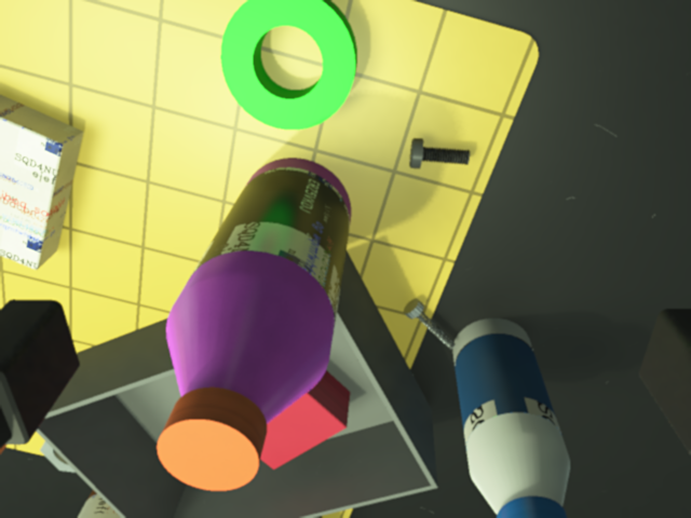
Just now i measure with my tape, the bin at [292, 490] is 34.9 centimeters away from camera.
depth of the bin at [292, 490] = 34.9 centimeters
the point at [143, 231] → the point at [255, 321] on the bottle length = 16.1 centimeters
